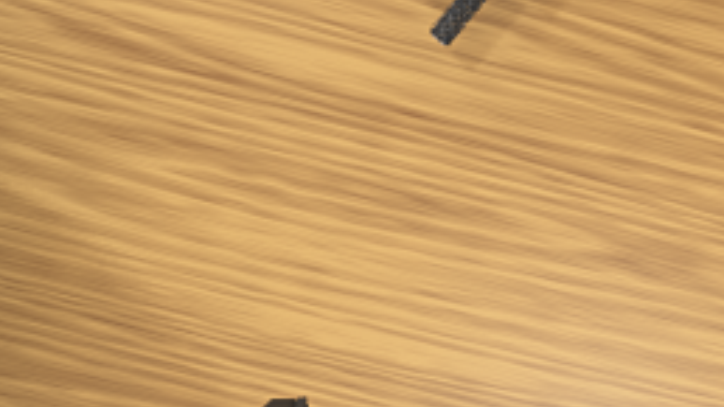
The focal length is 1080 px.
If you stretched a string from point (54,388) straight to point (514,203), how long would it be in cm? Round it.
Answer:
Somewhere around 11 cm.
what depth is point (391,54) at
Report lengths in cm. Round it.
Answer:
Looks like 21 cm.
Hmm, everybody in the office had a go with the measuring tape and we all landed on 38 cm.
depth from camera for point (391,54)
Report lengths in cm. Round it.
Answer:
From what you told me, 38 cm.
